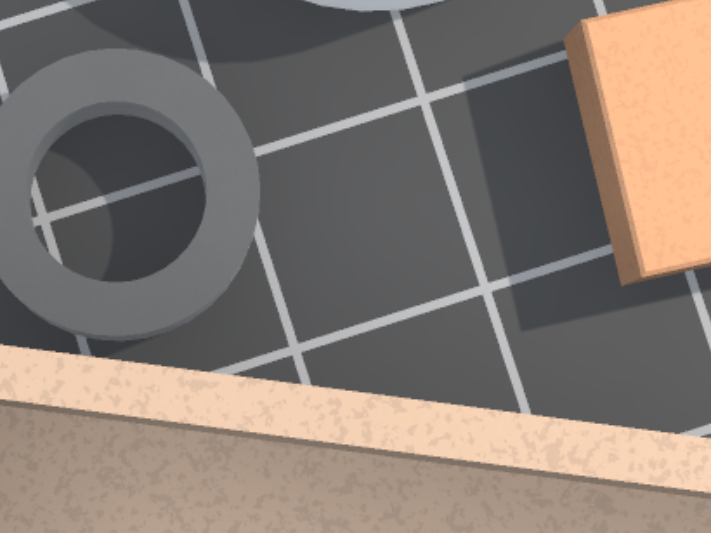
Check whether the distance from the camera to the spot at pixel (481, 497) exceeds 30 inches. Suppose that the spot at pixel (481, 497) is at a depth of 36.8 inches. yep
